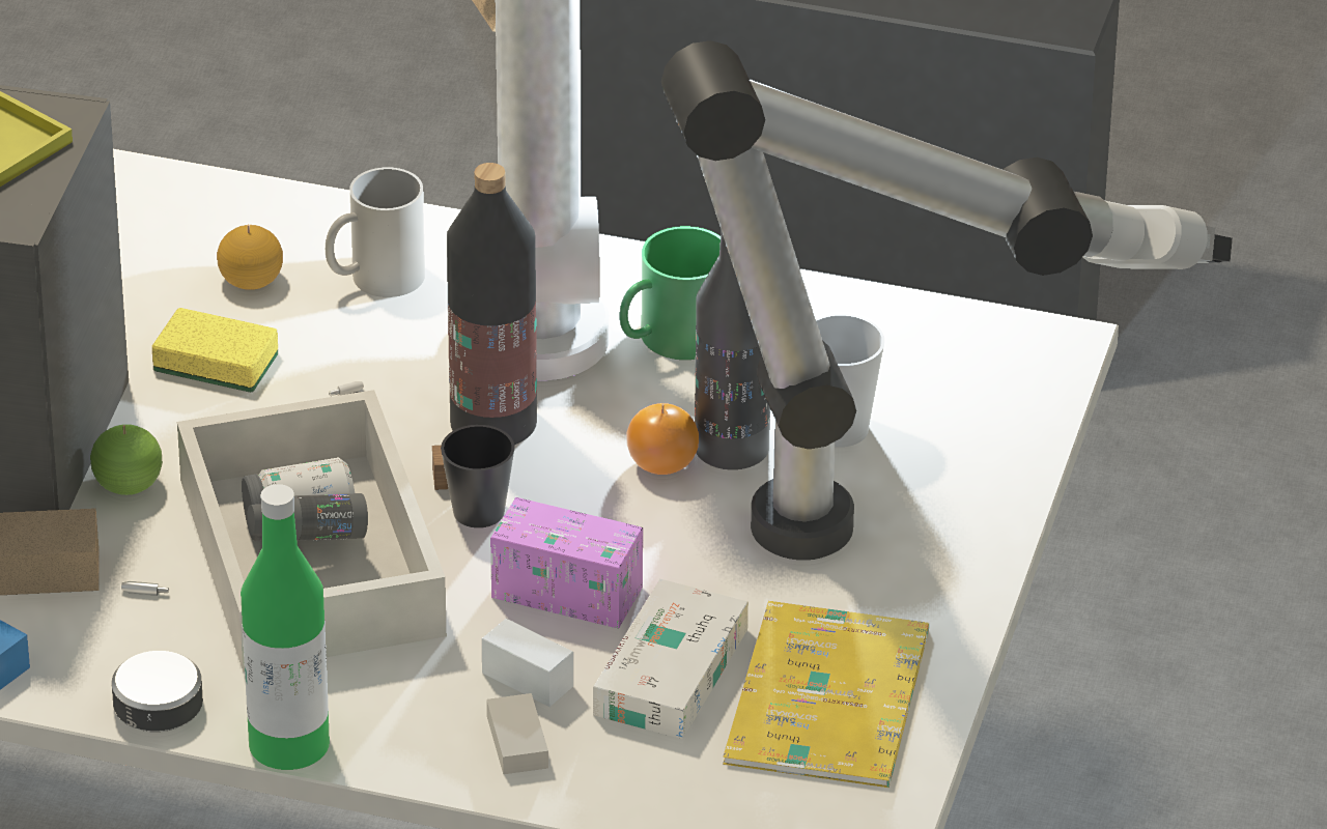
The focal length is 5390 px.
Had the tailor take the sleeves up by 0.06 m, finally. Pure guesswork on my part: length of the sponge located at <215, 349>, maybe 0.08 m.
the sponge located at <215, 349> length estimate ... 0.12 m
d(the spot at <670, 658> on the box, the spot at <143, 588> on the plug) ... 0.53 m
